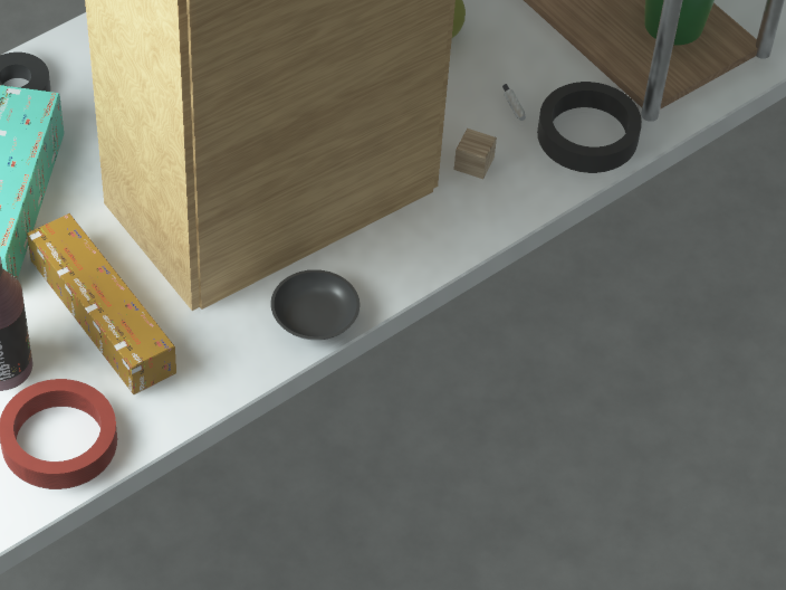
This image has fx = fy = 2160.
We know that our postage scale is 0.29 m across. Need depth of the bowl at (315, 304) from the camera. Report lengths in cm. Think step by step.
Physical size ≈ 8.1 cm
Edge pixels: (270, 305), (358, 305)
Size in the image = 358 - 270 = 88 px
Distance from the camera = focal length * physical size / size in the image = 2160 * 8.1 / 88 = 198.8 cm
